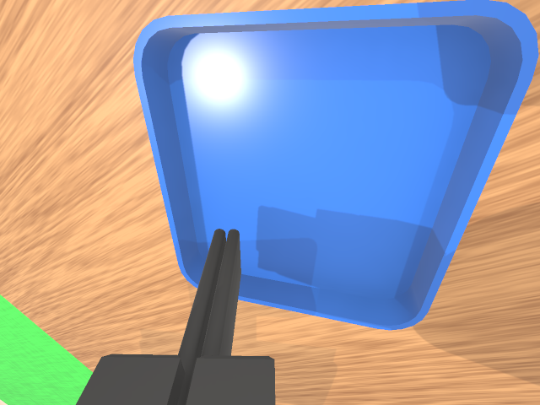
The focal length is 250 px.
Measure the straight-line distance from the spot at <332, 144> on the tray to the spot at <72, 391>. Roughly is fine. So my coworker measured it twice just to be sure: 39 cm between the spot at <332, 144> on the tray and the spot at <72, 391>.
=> 39 cm
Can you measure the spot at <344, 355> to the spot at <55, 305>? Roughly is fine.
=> approx. 21 cm
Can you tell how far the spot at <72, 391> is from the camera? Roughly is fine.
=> approx. 28 cm
